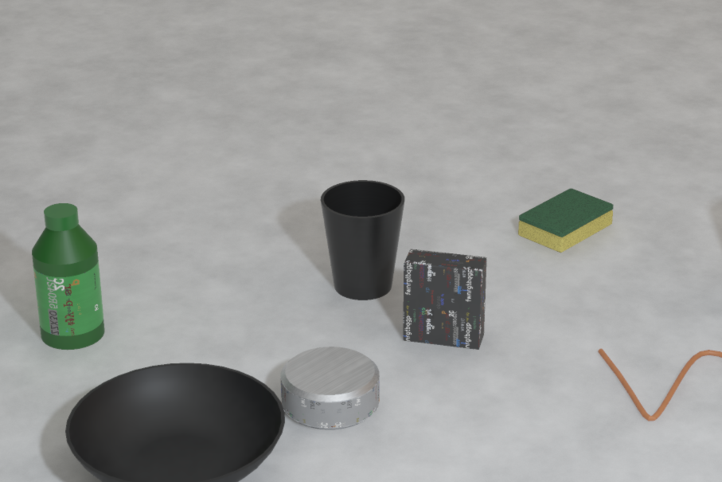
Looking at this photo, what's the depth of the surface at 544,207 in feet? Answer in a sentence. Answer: In camera coordinates, the surface at 544,207 has a depth of 5.7 ft.
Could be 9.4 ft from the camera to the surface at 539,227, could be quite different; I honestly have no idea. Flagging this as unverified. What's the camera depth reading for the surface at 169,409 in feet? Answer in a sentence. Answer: The surface at 169,409 has a depth from the camera of 4.6 ft.
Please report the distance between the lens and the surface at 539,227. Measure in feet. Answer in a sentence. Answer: Along the camera's viewing axis, the surface at 539,227 is 5.6 ft out.
